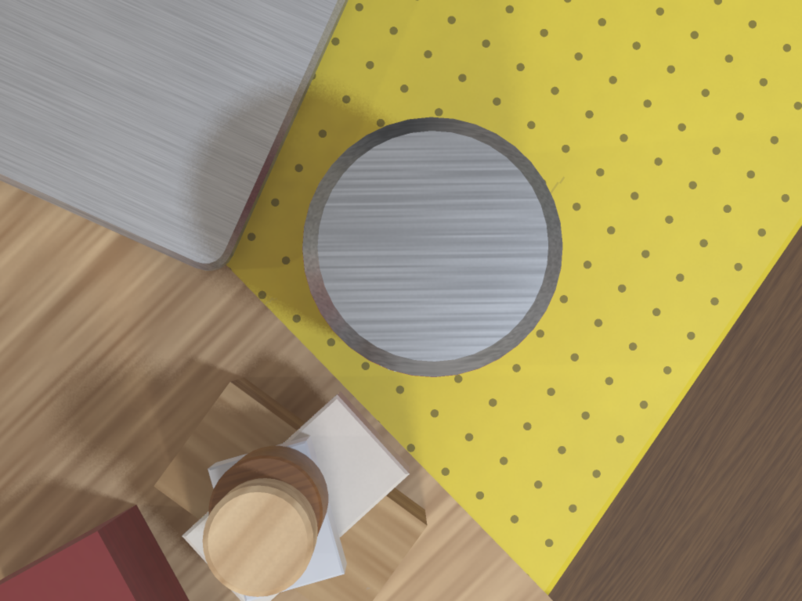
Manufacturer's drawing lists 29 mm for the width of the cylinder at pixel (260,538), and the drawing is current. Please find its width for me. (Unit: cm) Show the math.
Real span = 2.9 cm (from the question)
So the width is 2.9 cm.
